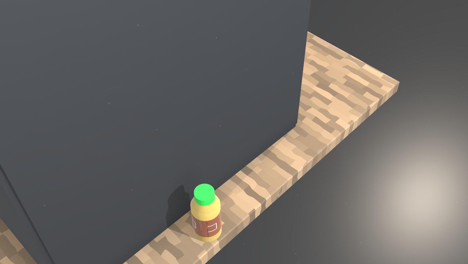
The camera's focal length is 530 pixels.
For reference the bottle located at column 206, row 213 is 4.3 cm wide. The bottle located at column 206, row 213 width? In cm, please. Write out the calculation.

Real size ≈ 4.3 cm (given)
No estimate is needed, so the answer is 4.3 cm.
